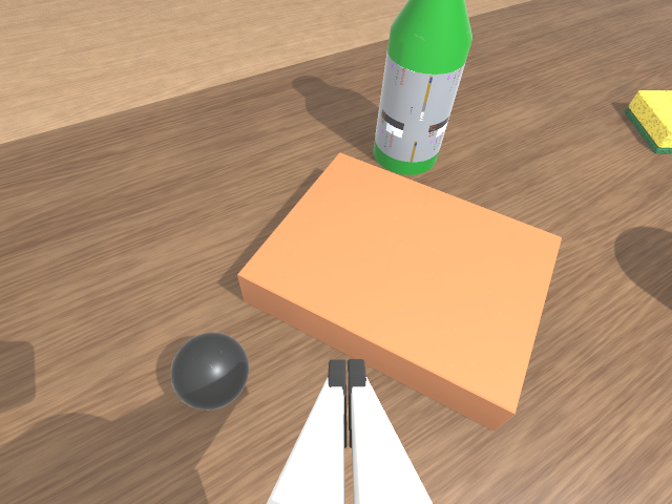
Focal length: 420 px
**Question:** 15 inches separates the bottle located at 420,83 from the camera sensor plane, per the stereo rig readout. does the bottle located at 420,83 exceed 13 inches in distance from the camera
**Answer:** Yep

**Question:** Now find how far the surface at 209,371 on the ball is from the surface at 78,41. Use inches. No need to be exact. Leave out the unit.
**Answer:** 128

